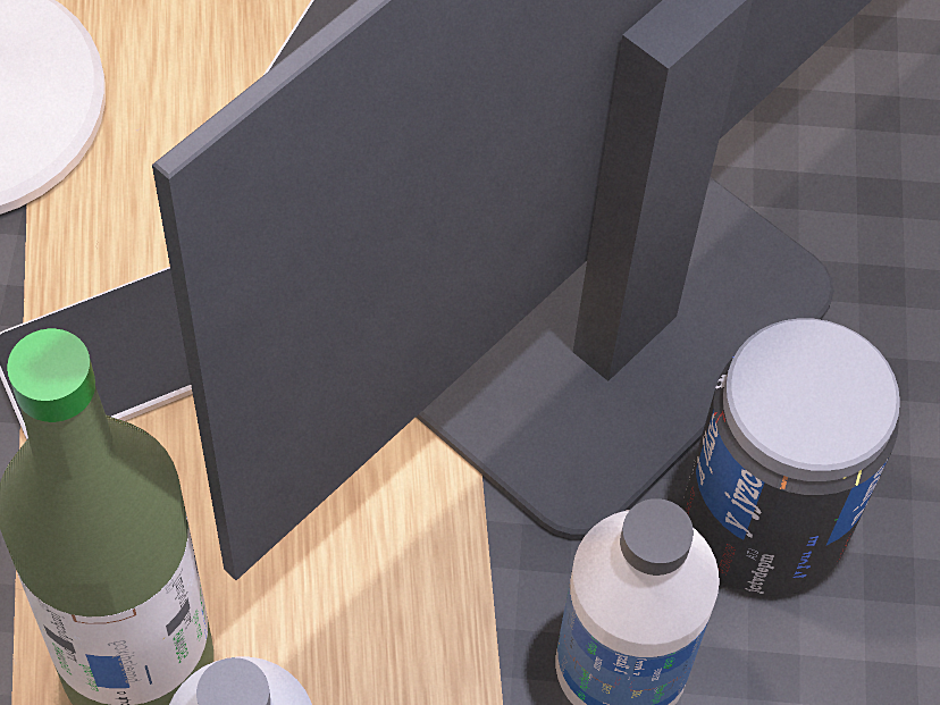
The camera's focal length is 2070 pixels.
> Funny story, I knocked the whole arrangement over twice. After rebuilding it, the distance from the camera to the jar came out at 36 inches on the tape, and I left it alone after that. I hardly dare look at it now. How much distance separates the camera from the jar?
36 inches
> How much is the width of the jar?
3.2 inches
